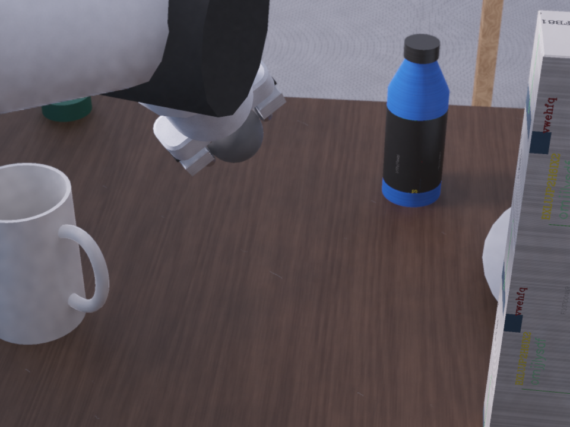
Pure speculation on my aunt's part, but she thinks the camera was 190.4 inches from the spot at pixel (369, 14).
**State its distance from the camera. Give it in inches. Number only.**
119.1

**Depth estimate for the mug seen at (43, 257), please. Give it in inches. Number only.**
32.3

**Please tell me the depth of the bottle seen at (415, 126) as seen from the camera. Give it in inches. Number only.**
37.9

